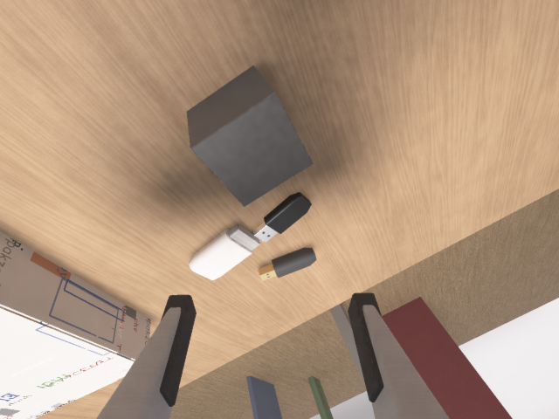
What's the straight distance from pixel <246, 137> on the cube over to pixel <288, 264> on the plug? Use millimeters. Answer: 124 mm.
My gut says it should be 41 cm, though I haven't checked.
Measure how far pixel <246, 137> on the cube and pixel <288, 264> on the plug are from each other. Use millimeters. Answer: 124 mm.
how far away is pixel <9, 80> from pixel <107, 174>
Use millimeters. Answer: 48 mm.
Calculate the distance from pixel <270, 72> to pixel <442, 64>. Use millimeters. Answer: 95 mm.
